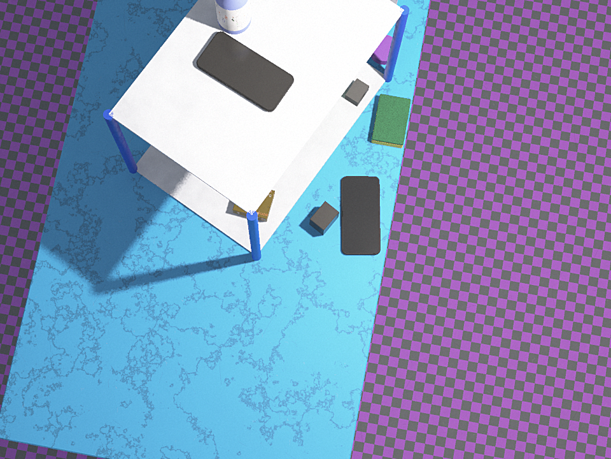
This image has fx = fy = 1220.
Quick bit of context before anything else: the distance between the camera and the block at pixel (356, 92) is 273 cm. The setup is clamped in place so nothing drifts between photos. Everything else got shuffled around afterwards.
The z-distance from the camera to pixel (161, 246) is 268 cm.
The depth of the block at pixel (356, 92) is 273 cm.
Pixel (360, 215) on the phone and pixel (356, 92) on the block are 28 cm apart.
